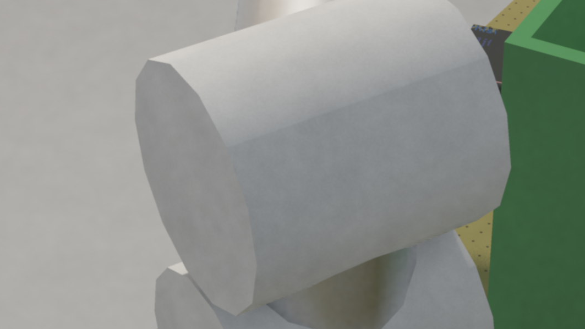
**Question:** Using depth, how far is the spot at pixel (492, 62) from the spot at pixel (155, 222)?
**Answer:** Approximately 1202 mm

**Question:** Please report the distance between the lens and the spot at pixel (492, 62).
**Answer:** Approximately 989 mm

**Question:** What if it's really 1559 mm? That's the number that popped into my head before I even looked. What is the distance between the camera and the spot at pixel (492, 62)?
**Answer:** Approximately 989 mm

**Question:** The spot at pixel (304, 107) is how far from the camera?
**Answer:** Approximately 488 mm

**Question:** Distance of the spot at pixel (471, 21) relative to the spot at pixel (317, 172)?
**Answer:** Approximately 2072 mm

